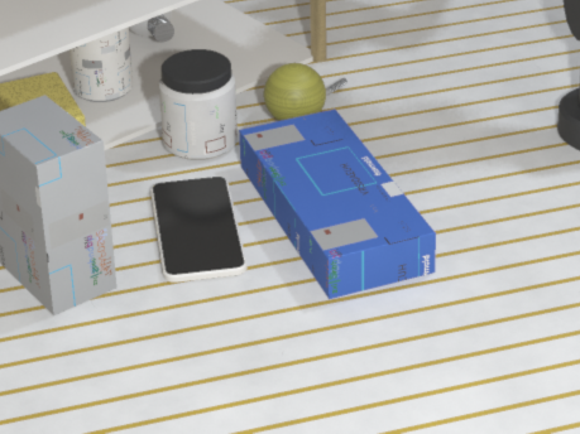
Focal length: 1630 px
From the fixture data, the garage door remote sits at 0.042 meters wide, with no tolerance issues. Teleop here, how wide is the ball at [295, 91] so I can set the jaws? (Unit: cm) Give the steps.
Depth: about 171.4 cm
Edge pixels: (264, 96), (324, 83)
Span in pixels = sqrt((324 - 264)^2 + (96 - 83)^2) = 61 px
Actual span = depth * span in pixels / focal length = 171.4 * 61 / 1630 = 6.4 cm
